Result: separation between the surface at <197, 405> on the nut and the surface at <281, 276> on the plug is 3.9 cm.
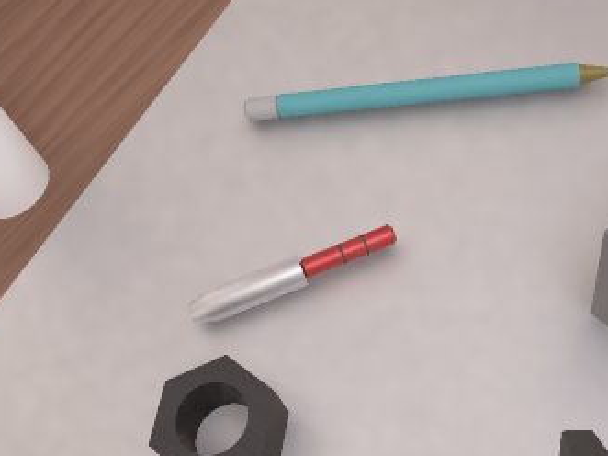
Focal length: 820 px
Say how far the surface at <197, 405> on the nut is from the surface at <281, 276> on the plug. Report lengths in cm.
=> 3.9 centimeters
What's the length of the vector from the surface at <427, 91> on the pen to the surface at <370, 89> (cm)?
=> 1.6 centimeters
